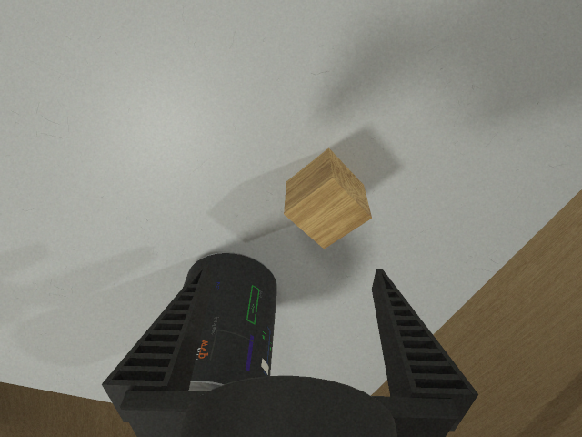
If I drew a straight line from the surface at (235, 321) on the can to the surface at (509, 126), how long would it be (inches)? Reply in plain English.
About 8 inches.
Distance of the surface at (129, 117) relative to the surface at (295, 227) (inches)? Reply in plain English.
5.1 inches
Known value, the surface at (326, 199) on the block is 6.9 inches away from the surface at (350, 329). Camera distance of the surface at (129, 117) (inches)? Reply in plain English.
8.4 inches from the camera.
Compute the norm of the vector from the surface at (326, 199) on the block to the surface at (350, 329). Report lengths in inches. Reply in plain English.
From what you told me, 6.9 inches.
